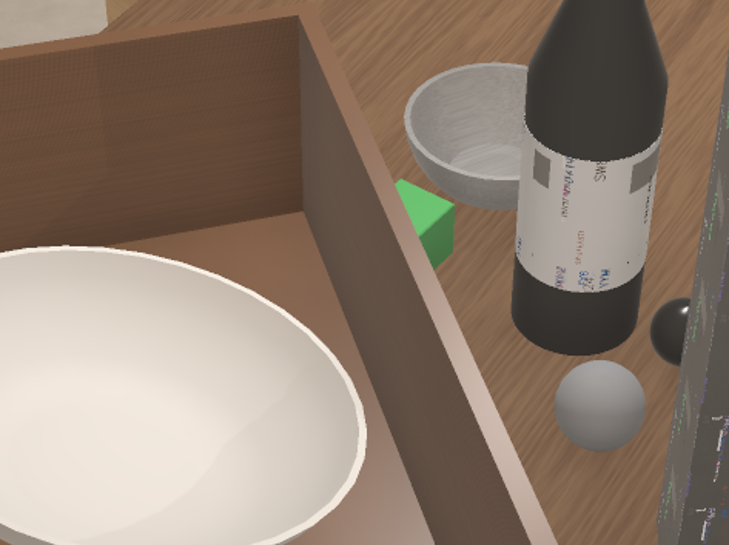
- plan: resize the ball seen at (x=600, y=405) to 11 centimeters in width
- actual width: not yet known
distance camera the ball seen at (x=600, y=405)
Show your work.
Real size ≈ 3.8 cm
Edges: (555, 406), (645, 406)
Size in pixels = 645 − 555 = 90 px
Focal length ≈ 1990 px
Depth = focal length × real size / size in pixels = 1990 × 3.8 / 90 = 84.0 cm
